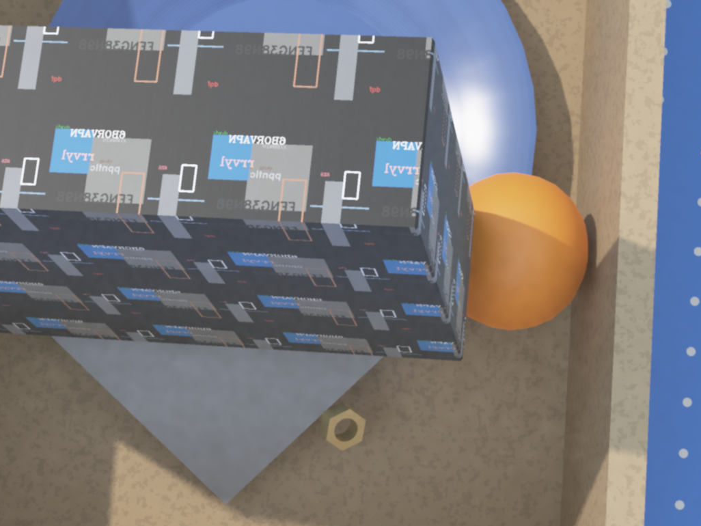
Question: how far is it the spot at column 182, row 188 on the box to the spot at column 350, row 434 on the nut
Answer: 22.3 cm

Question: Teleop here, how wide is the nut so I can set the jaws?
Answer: 2 cm

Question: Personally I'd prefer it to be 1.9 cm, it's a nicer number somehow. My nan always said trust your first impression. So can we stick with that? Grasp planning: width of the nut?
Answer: 2 cm

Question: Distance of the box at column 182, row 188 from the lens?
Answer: 55.5 cm

